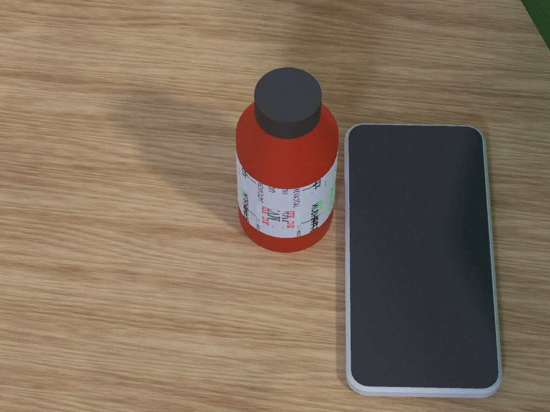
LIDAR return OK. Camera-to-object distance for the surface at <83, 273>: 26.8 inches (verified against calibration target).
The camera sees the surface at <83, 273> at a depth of 26.8 inches.
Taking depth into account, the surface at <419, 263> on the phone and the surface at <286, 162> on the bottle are 3.8 inches apart.
